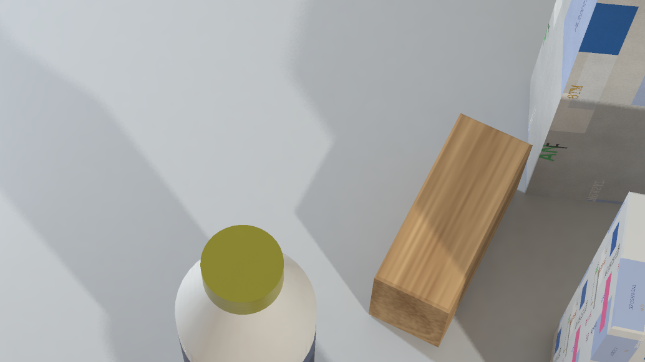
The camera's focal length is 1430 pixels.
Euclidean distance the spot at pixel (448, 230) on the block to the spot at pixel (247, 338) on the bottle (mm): 142
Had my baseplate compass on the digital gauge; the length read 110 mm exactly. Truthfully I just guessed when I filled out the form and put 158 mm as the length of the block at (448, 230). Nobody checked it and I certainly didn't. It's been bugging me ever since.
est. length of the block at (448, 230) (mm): 102
